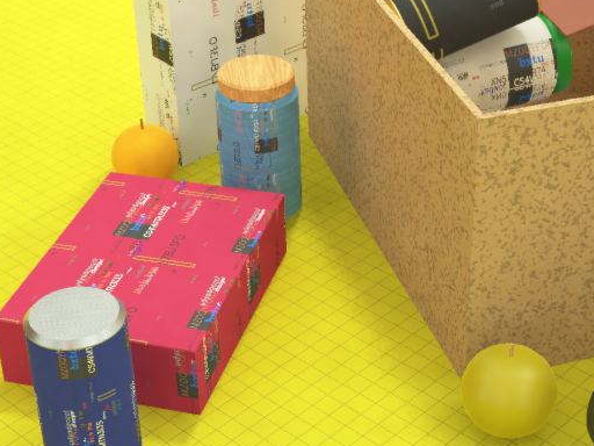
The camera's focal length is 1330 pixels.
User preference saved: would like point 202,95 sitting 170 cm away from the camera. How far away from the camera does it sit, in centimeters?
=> 123.3 cm or so.
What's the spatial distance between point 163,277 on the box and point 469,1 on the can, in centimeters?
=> 34.7 cm
